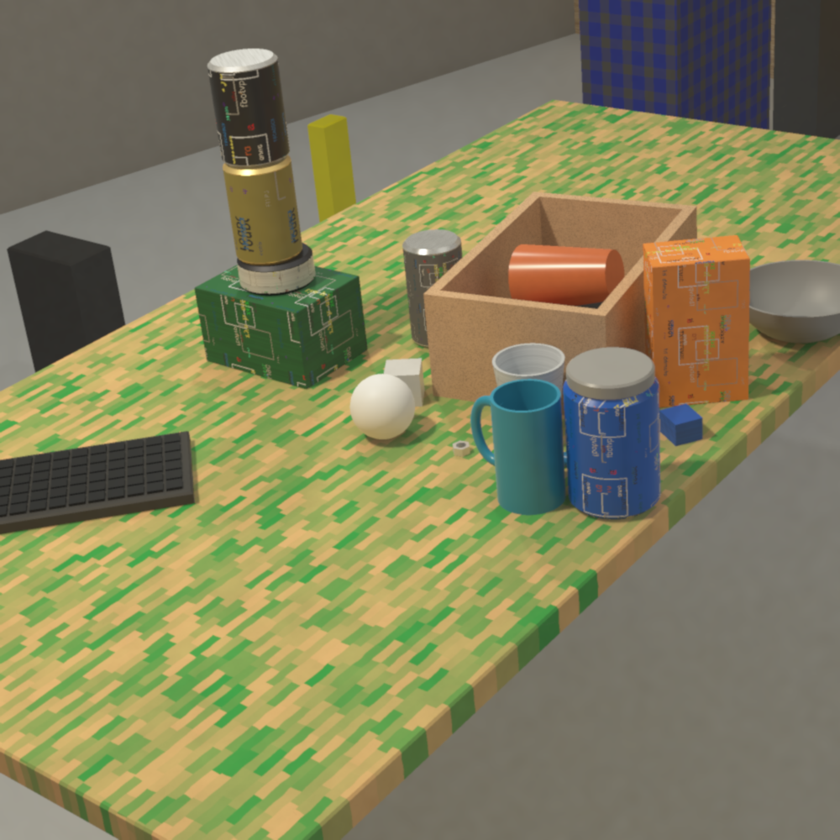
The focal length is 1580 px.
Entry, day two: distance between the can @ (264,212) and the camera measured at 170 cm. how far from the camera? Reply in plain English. That's 170 cm.
